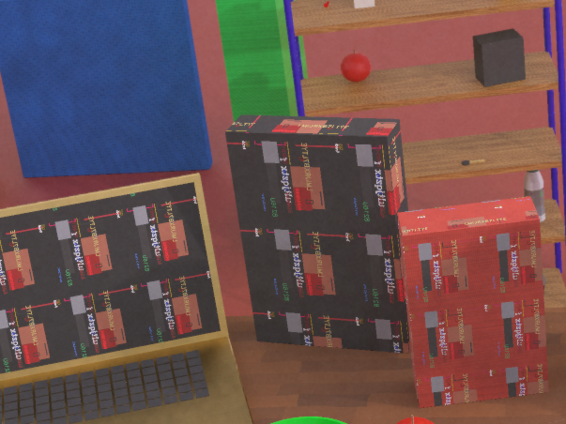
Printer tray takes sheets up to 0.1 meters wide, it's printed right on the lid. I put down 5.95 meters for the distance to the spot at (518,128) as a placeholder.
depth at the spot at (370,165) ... 1.8 meters
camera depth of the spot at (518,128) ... 4.41 meters
